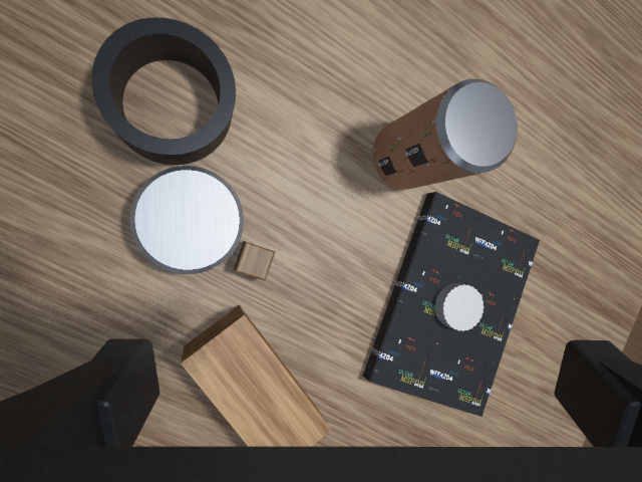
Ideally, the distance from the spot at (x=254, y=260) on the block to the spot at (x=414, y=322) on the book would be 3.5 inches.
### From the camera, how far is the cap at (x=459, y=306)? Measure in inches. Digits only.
15.4

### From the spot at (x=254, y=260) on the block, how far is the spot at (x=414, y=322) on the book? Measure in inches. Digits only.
6.5

